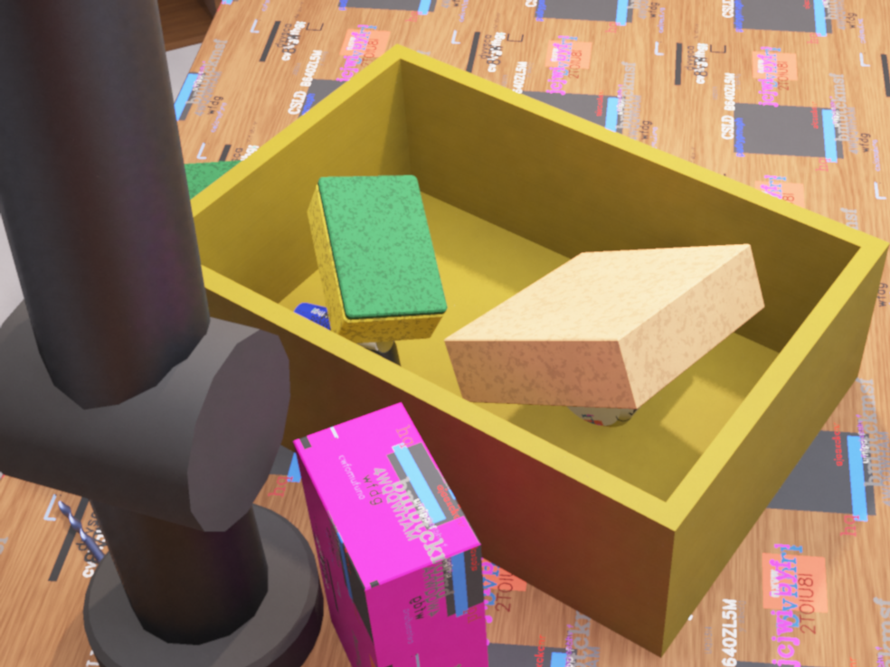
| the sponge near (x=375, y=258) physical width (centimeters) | 7.1 |
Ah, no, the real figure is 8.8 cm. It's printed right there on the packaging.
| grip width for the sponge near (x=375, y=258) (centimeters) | 8.8 |
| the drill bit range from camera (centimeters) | 101.8 |
